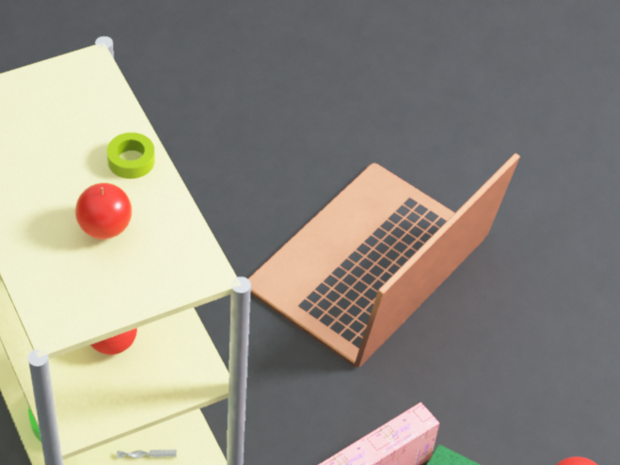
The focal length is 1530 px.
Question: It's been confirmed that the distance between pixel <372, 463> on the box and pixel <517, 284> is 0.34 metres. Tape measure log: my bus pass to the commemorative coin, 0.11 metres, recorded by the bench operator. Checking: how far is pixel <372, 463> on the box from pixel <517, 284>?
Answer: 0.34 metres

